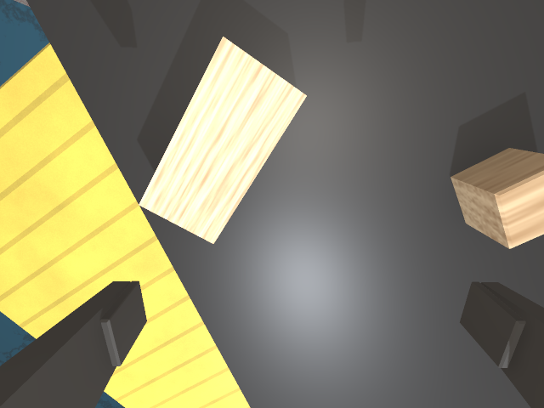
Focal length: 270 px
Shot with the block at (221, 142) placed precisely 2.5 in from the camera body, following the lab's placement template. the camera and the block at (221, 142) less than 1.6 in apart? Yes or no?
no
